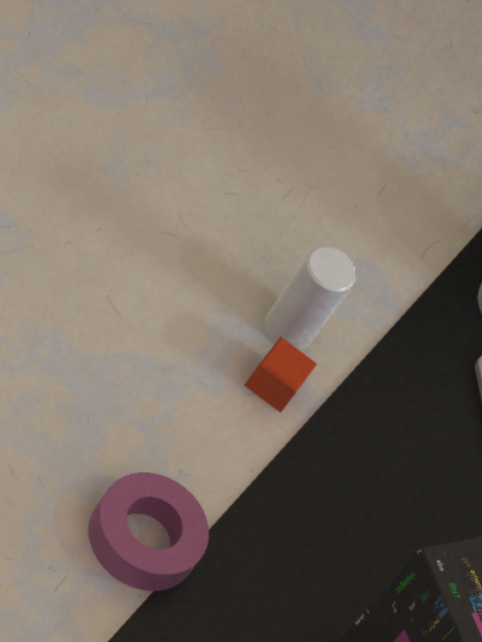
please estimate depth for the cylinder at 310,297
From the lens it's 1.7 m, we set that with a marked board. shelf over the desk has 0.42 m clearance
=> 1.7 m.
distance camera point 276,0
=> Approximately 1.89 m.
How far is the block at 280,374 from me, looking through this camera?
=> Approximately 1.7 m.
